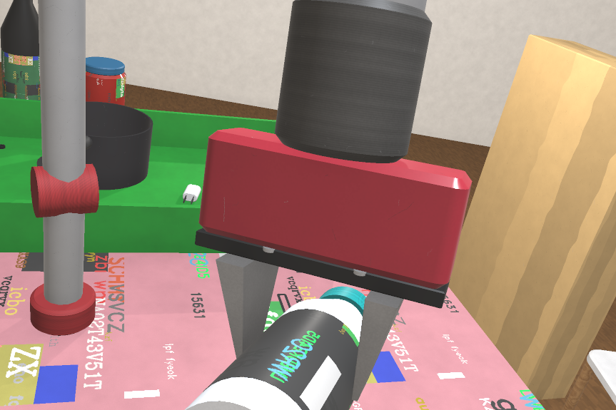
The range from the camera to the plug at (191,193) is 99.2 cm.
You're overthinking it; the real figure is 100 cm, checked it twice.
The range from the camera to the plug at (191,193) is 100 cm.
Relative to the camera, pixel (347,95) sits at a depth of 18.3 cm.
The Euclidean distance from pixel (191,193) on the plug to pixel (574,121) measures 142.3 cm.
